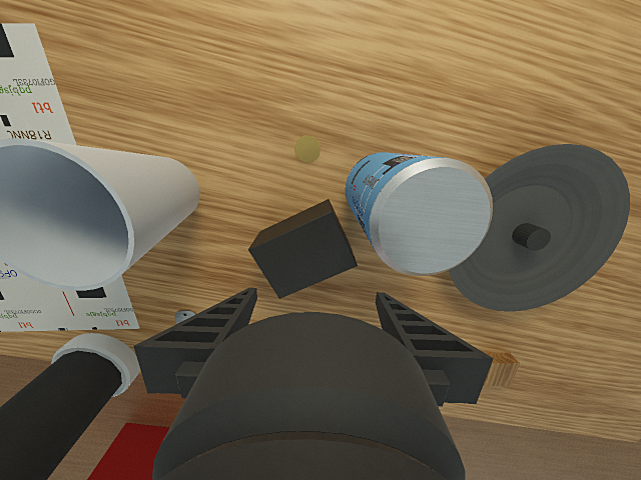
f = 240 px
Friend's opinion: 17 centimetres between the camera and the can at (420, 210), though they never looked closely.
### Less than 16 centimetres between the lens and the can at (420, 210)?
yes

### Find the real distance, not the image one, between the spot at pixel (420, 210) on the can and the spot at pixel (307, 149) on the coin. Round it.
around 14 centimetres

